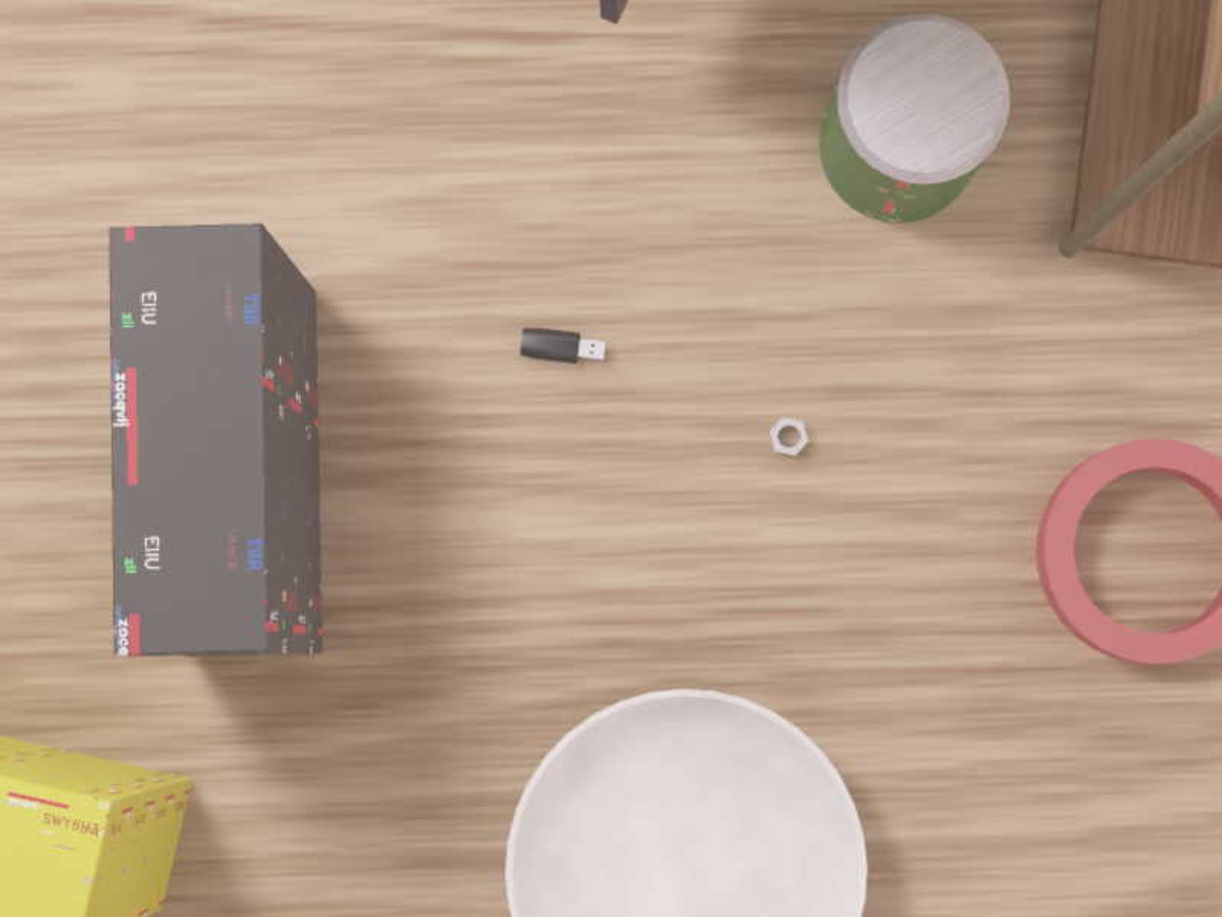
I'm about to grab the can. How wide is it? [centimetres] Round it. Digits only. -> 7
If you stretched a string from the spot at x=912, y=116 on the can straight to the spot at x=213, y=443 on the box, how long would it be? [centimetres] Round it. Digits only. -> 33
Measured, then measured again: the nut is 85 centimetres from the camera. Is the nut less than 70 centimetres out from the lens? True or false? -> false
